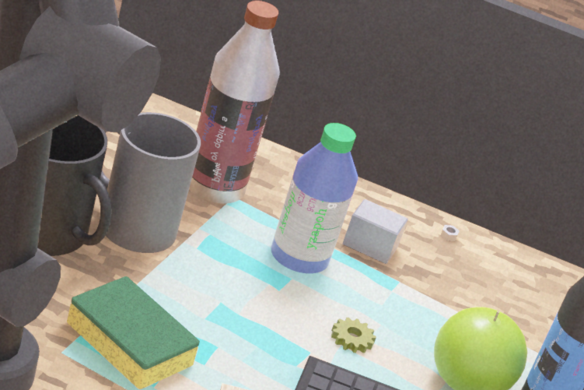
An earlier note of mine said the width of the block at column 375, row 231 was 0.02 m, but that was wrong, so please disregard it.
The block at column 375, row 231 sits 1.55 m from the camera.
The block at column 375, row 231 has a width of 0.05 m.
